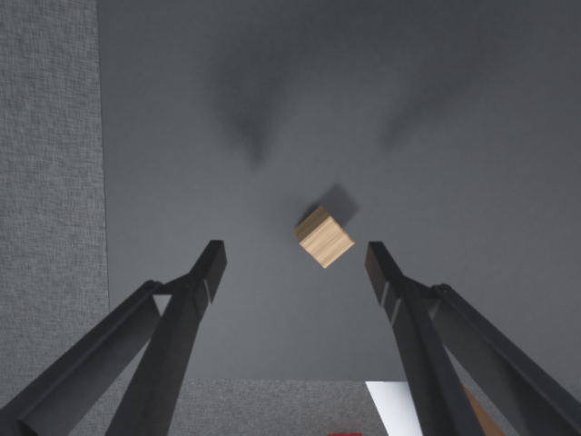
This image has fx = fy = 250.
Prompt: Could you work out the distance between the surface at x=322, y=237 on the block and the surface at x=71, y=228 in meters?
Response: 0.963 m

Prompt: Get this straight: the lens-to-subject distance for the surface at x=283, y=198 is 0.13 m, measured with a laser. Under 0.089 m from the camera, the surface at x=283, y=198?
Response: no

